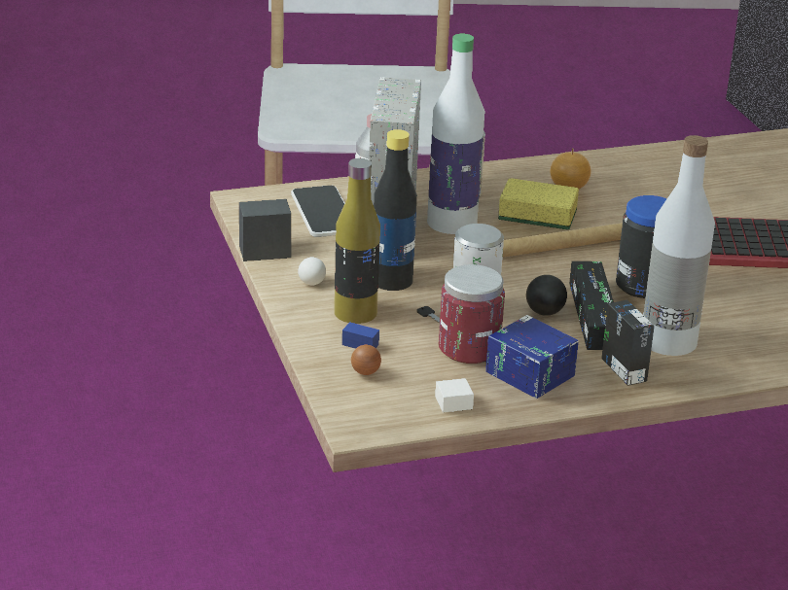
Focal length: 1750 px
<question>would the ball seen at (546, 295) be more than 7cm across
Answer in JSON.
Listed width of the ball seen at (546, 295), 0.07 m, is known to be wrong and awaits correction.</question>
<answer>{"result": false}</answer>
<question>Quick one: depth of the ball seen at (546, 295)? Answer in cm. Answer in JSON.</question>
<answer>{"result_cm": 239}</answer>
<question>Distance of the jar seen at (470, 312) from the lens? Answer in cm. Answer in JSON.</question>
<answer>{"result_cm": 227}</answer>
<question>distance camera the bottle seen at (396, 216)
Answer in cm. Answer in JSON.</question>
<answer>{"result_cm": 242}</answer>
